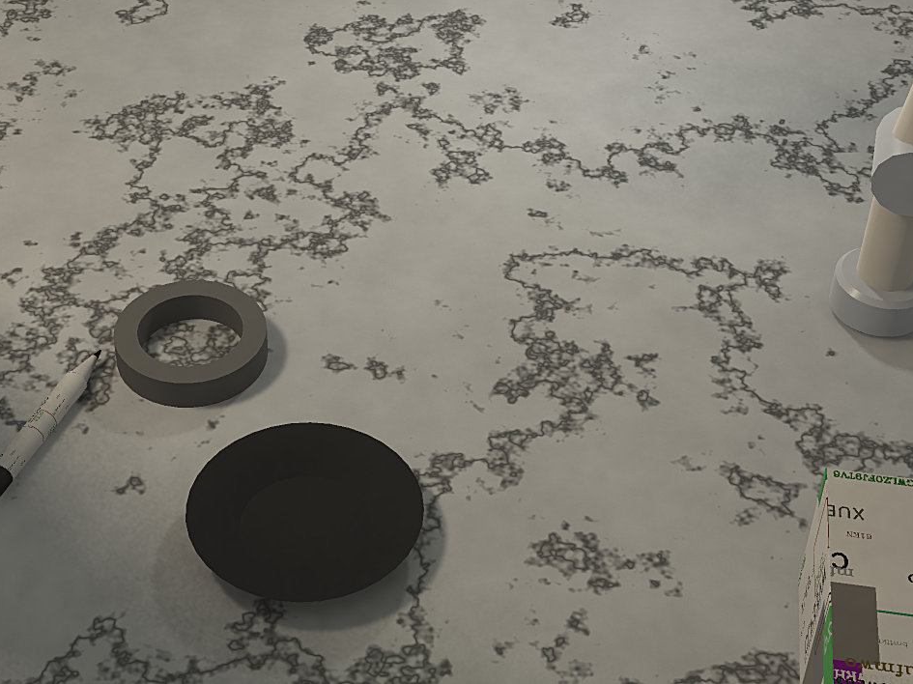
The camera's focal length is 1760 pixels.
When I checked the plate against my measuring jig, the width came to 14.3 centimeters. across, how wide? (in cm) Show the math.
Real size = 14.3 cm (your figure)
There's nothing to calculate: the width is 14.3 cm.
